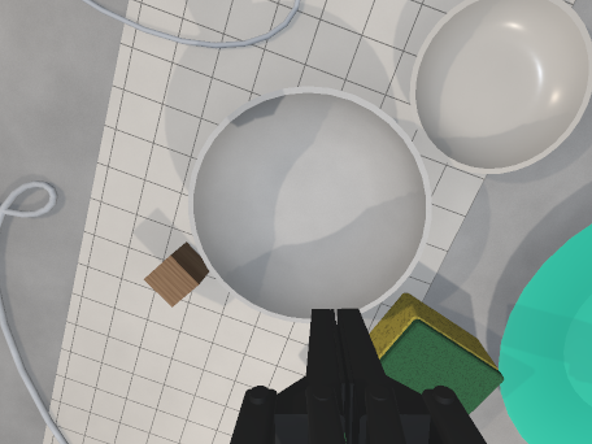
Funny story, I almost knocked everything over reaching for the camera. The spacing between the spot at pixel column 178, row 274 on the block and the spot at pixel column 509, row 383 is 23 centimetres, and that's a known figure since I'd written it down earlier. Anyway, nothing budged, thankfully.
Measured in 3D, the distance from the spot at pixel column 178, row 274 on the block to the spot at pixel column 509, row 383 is 23 centimetres.
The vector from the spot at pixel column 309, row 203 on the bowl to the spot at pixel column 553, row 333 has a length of 18 centimetres.
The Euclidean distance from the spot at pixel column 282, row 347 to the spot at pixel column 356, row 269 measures 9 centimetres.
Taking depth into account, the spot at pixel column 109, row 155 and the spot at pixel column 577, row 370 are 35 centimetres apart.
